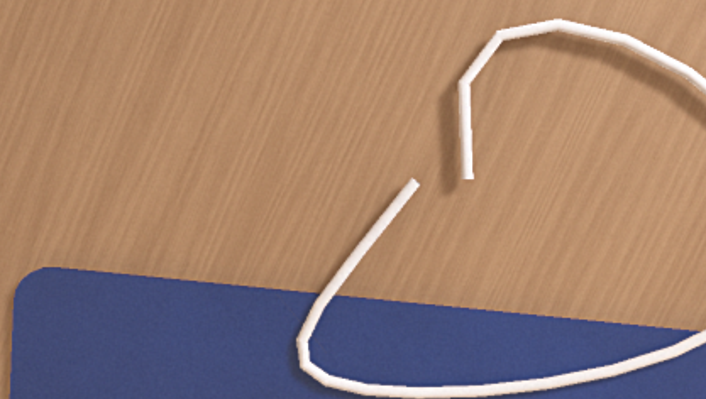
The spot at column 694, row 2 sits 30.6cm from the camera.
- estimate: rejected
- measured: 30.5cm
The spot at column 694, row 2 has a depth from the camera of 30.5cm.
